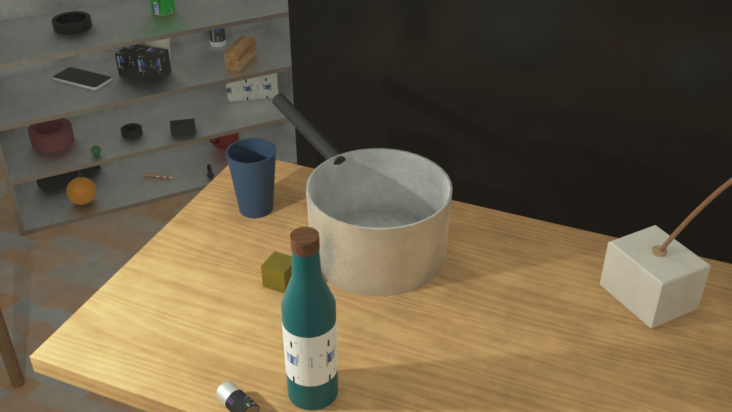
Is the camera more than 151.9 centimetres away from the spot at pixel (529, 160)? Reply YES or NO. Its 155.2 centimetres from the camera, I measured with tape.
YES
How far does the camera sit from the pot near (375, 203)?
The depth is 133.7 centimetres.
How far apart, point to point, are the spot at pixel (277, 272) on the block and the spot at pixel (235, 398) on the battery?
22.6 centimetres
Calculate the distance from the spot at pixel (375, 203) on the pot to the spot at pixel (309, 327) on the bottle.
Straight line: 43.1 centimetres.
